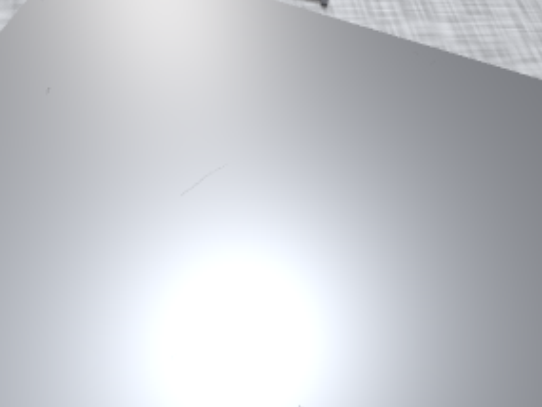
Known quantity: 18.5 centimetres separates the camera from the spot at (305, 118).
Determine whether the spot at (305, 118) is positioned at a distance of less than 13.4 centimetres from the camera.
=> no
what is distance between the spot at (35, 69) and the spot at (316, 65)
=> around 11.1 centimetres
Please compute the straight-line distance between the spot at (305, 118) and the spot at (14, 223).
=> around 10.8 centimetres
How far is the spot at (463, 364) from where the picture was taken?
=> around 14.5 centimetres
